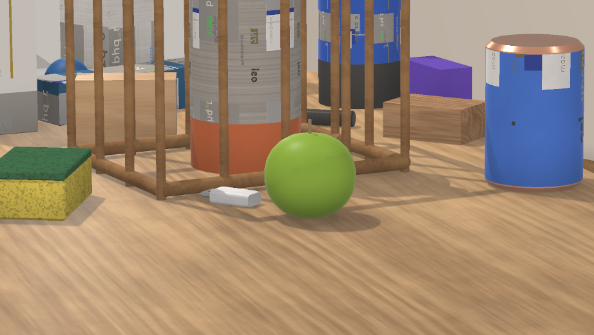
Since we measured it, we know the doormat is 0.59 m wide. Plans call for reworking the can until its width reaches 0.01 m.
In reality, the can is 0.07 m wide.
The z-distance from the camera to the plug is 1.89 m.
